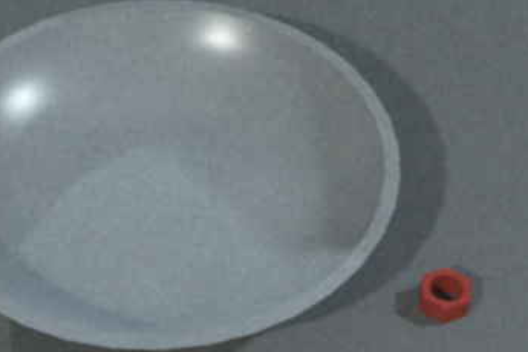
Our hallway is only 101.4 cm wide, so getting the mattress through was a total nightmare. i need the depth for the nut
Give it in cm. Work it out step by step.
True size ~ 1.0 cm
Edges: (420, 295), (470, 295)
Apparent size = 470 - 420 = 50 px
Focal length ~ 1350 px
Depth = focal length * true size / apparent size = 1350 * 1.0 / 50 = 27.0 cm
